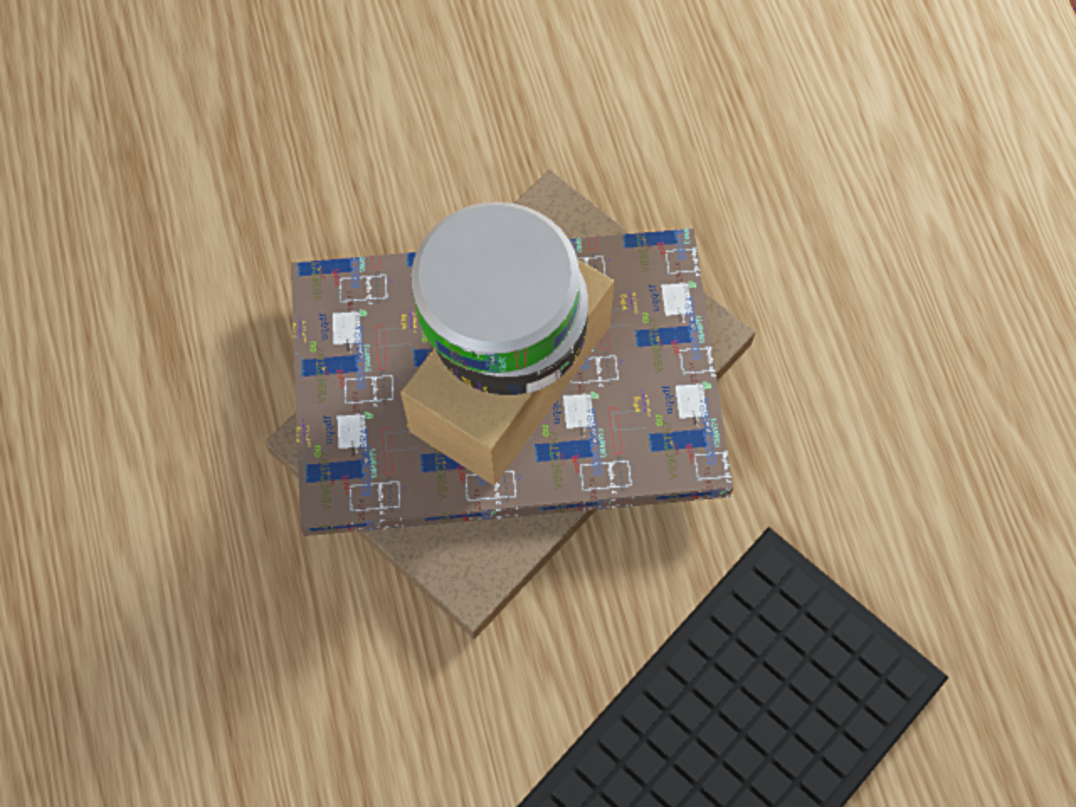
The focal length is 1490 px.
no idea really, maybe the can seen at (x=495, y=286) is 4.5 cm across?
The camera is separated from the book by 85.7 cm.
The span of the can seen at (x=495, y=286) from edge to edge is 8.3 cm.
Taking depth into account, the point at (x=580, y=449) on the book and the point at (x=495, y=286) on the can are 14.5 cm apart.
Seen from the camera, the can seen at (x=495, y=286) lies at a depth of 74.9 cm.
